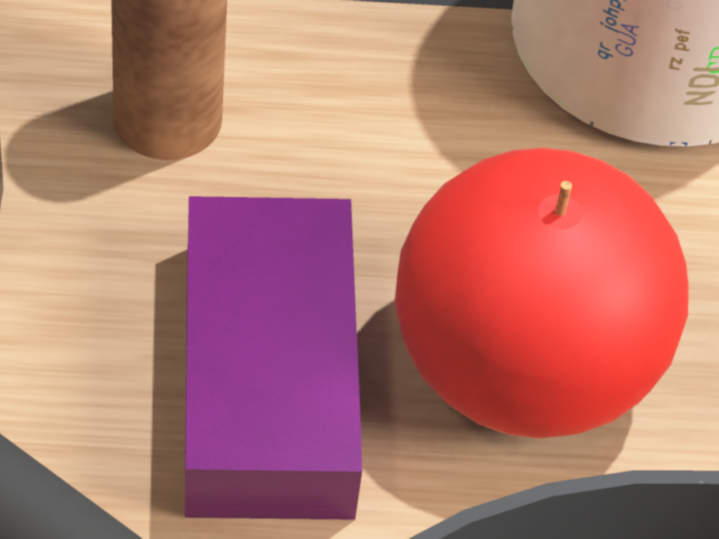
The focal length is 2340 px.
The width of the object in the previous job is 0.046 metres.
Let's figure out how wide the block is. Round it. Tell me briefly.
Close to 0.04 metres.
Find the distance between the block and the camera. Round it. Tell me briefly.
Around 0.57 metres.
